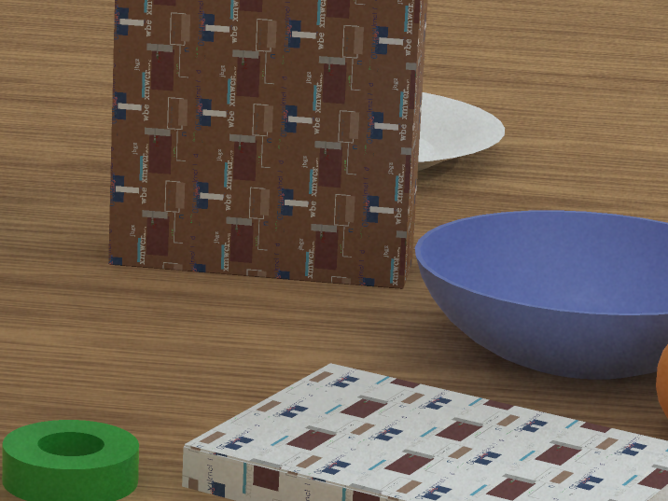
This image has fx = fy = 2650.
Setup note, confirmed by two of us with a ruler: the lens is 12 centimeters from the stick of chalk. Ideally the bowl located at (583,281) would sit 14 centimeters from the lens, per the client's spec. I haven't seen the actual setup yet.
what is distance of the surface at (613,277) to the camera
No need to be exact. 156 centimeters
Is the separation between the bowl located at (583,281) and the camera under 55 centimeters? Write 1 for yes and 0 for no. 0
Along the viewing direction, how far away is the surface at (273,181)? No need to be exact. 158 centimeters
